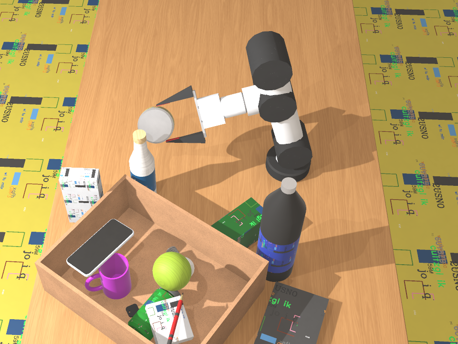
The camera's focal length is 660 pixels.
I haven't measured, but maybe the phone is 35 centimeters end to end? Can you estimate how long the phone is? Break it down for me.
Depth: about 144.6 cm
Endpoints: (76, 269), (124, 224)
Span in the image = sqrt((124 - 76)^2 + (269 - 224)^2) = 66 px
Real span = depth * span in the image / focal length = 144.6 * 66 / 660 = 14.5 cm
